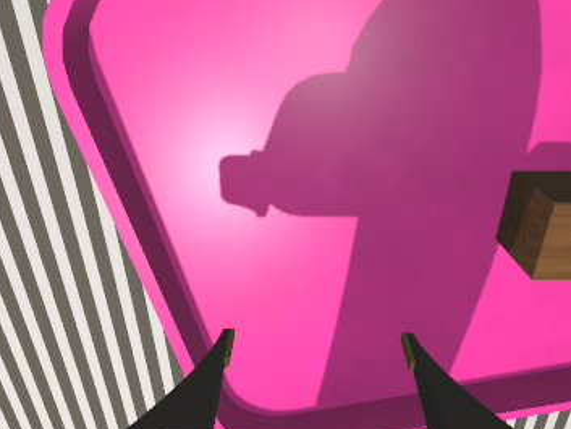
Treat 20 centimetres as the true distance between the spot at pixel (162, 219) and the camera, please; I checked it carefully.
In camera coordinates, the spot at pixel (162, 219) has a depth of 20 centimetres.
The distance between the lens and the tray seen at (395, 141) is 18.2 centimetres.
